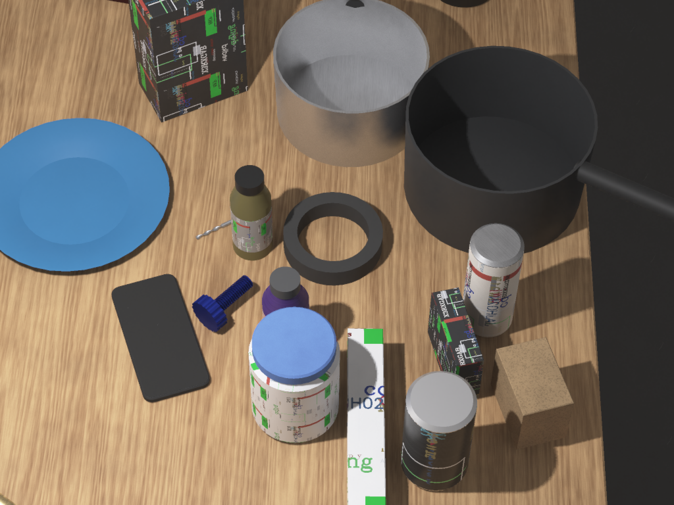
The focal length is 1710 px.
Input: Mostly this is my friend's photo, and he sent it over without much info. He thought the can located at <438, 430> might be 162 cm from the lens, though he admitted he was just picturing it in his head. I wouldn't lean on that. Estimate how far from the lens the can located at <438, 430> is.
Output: 156 cm
